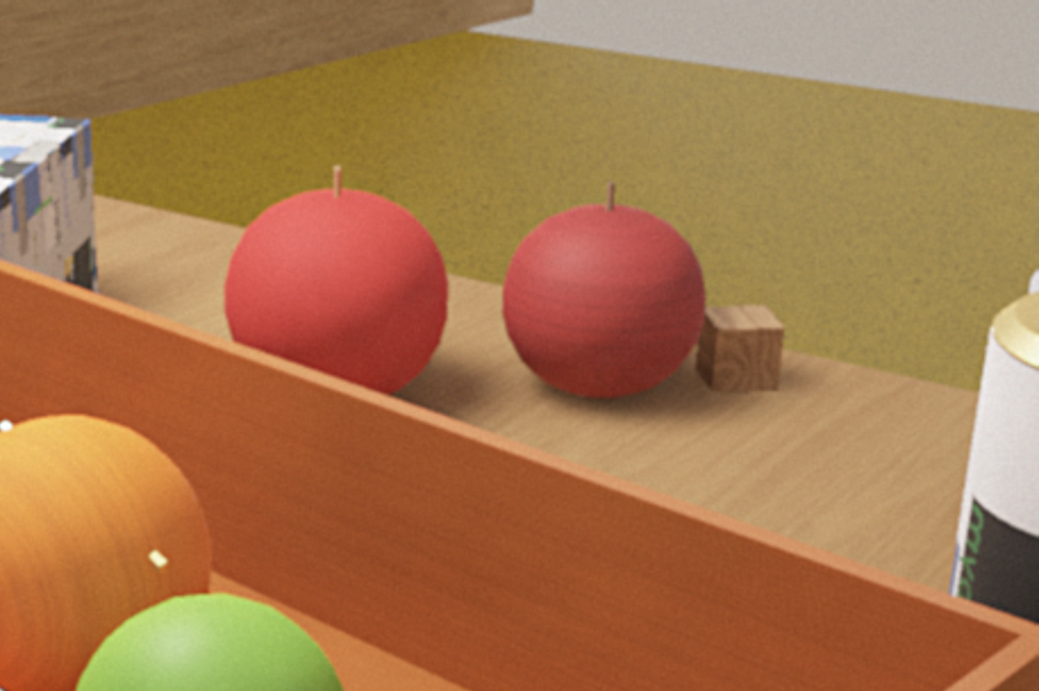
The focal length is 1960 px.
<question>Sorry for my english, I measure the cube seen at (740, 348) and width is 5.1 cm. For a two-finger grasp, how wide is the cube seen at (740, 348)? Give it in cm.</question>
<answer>5.1 cm.</answer>
